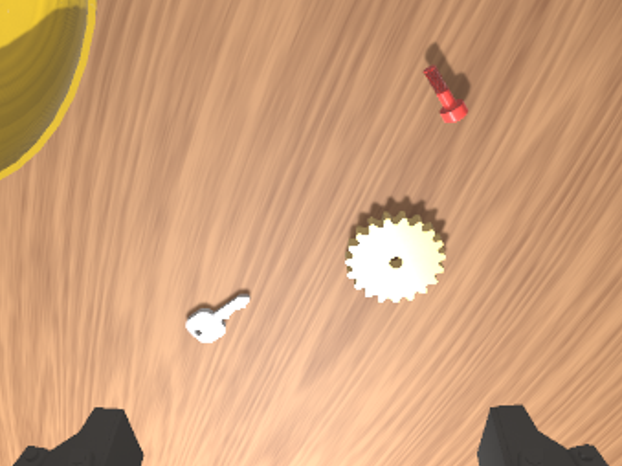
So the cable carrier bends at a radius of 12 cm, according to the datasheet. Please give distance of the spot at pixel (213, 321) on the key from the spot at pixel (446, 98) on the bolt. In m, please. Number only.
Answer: 0.162
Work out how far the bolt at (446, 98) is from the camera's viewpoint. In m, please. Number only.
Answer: 0.204
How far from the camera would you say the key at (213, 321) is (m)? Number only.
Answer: 0.272
